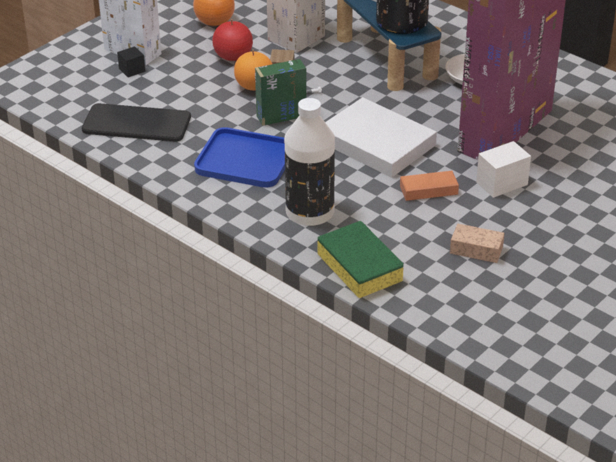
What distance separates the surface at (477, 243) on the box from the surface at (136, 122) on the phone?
Roughly 0.58 meters in a straight line.
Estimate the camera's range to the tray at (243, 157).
The camera is 2.12 meters from the tray at (243, 157).
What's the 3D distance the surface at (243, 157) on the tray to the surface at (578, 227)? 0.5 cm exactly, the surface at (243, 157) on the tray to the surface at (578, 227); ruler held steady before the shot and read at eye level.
That 0.5 cm doesn't fit this picture. I'd estimate 0.5 meters.
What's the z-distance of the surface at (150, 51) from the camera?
That's 2.32 meters.
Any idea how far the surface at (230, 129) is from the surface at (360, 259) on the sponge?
About 0.38 meters, straight-line.
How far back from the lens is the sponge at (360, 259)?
It's 1.89 meters away.
